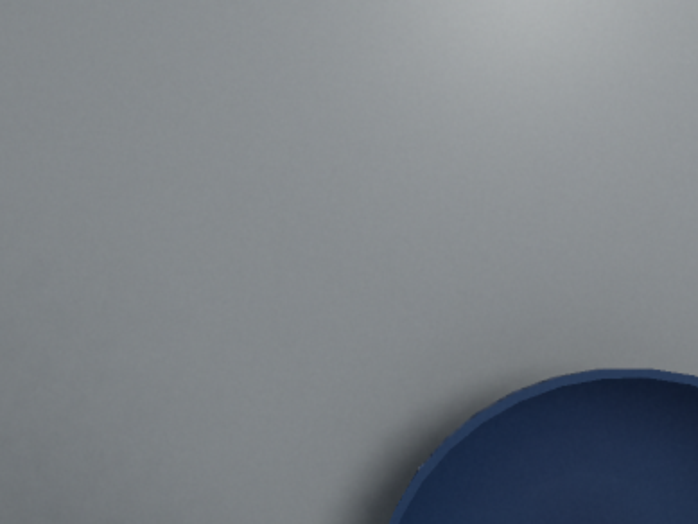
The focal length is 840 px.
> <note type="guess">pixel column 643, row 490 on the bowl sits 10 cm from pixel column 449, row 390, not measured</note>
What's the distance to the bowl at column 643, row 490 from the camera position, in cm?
about 31.5 cm
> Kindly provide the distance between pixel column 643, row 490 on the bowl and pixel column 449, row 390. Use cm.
about 7.9 cm
